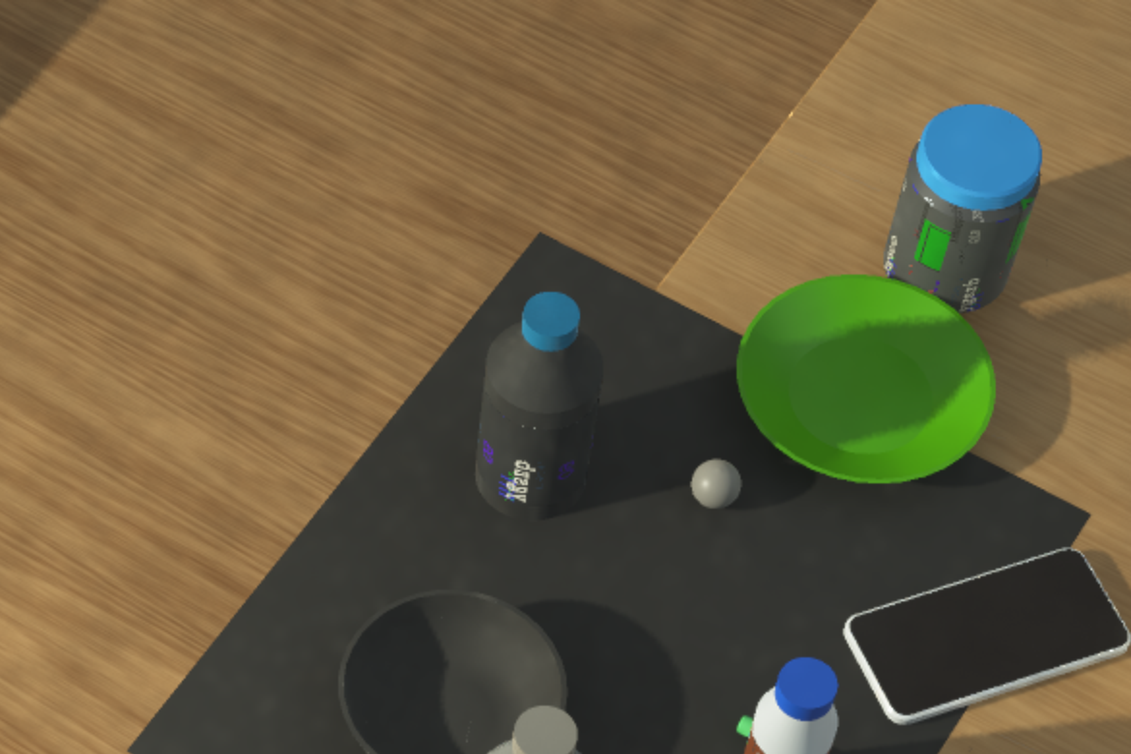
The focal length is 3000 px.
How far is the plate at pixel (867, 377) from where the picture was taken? 1.75 m.
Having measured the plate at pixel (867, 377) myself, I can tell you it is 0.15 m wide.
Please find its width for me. 0.15 m.
